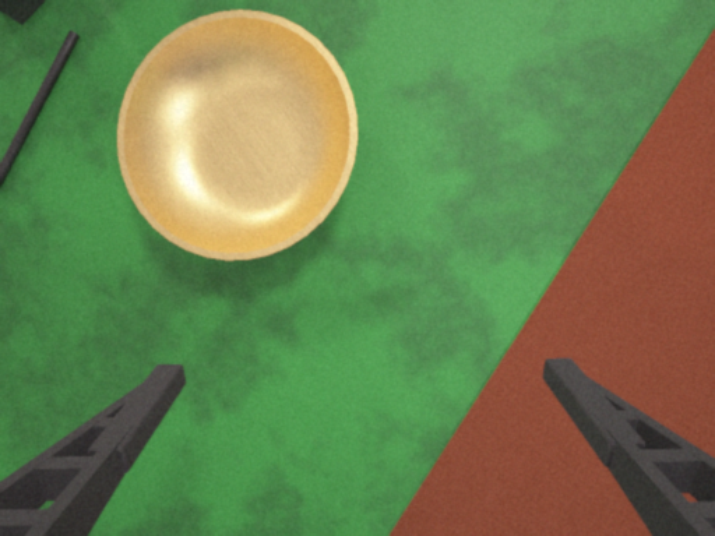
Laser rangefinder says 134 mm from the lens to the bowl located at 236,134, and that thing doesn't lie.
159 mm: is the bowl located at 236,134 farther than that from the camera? No
